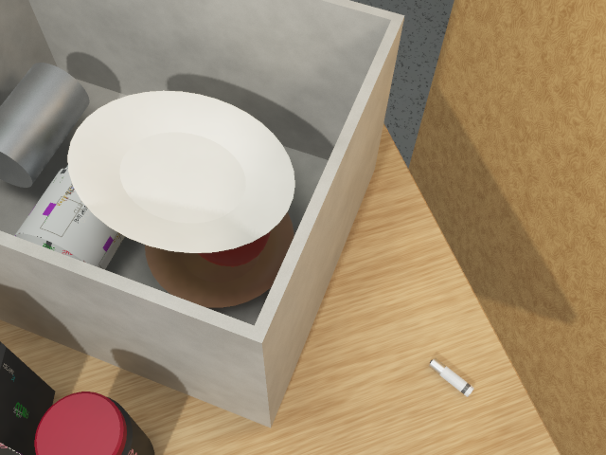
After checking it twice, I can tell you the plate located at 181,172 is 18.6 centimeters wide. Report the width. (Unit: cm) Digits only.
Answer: 18.6
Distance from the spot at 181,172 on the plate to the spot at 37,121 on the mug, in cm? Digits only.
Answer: 17.4
